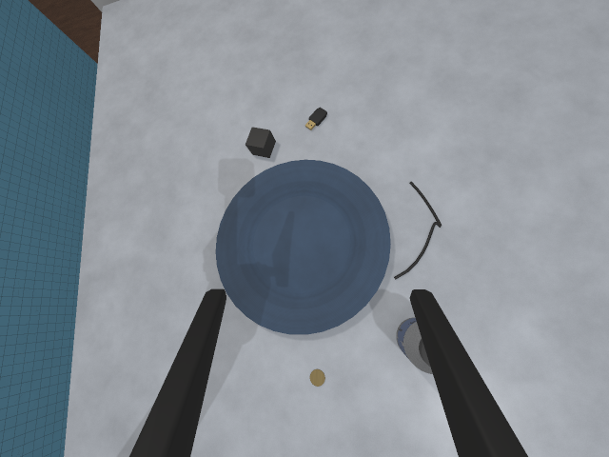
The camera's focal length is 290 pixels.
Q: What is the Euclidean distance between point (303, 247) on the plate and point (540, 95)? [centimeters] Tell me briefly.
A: Straight-line distance, point (303, 247) on the plate to point (540, 95): 38.5 cm.
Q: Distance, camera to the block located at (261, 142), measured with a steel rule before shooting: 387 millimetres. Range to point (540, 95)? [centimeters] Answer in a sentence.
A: The scene depth at point (540, 95) is 35.8 cm.
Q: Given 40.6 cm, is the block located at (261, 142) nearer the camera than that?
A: Yes
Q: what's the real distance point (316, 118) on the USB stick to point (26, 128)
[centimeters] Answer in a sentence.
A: The 3D distance between point (316, 118) on the USB stick and point (26, 128) comes to 53.3 cm.
